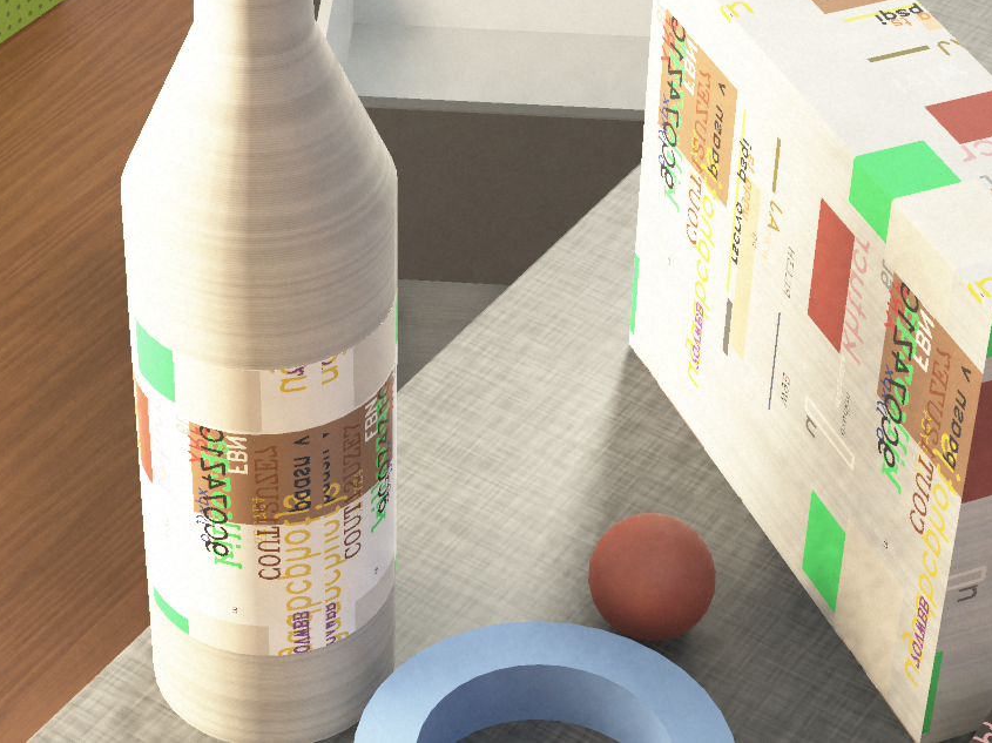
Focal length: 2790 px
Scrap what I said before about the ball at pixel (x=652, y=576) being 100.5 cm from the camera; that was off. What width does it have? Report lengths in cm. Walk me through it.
Depth ~ 86.6 cm
Opposite edges: (588, 576), (715, 576)
Size in the image = 715 - 588 = 127 px
Actual size = depth * size in the image / focal length = 86.6 * 127 / 2790 = 3.9 cm
